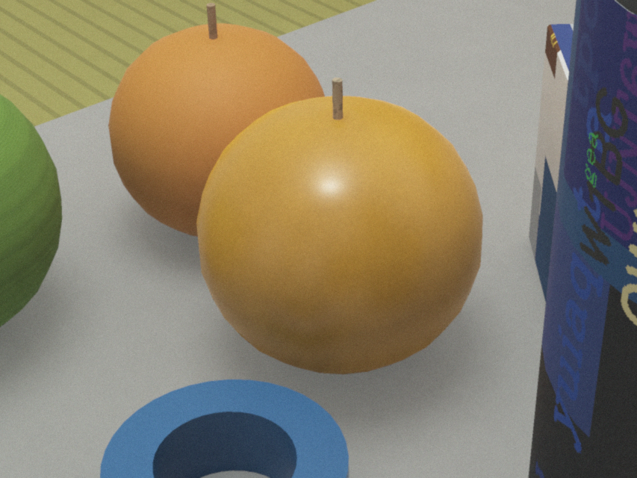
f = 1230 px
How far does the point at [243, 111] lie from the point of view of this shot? 0.34 meters.
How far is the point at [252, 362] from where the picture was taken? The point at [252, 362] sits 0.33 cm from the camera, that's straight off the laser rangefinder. That 0.33 cm doesn't fit this picture. I'd estimate 0.33 meters.
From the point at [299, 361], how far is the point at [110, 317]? 0.07 meters.
